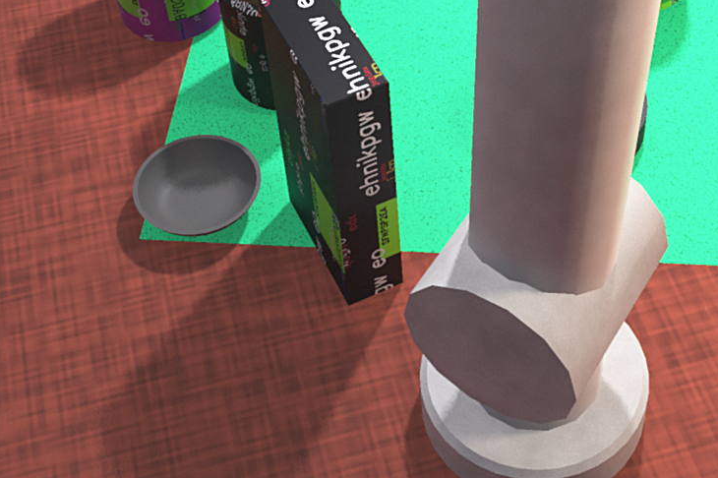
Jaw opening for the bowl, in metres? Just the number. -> 0.082
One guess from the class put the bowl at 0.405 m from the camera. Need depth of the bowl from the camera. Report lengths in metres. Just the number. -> 0.95
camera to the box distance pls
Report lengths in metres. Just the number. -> 0.772
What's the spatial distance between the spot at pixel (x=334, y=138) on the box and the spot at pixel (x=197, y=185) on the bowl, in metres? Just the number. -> 0.21
